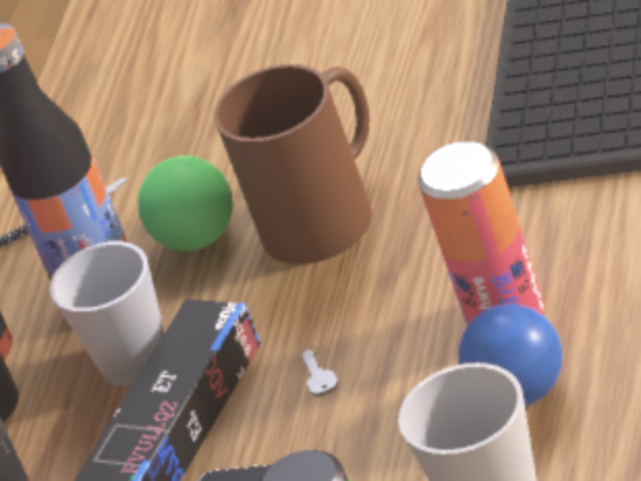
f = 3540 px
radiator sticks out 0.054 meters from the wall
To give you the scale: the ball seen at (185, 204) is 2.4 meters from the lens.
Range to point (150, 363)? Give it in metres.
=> Approximately 2.3 meters.
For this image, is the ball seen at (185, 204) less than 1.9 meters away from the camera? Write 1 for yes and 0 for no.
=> 0
